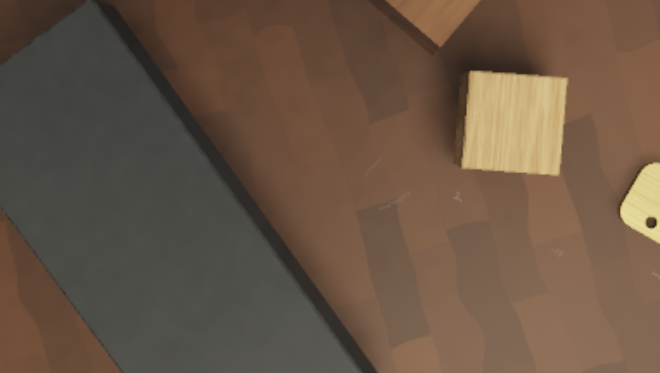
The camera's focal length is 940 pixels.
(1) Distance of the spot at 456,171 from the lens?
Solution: 30.4 cm
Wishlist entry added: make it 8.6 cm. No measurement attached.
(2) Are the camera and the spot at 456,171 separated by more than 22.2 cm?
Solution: Yes
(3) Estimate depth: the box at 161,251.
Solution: 28.4 cm
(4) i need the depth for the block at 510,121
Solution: 27.4 cm
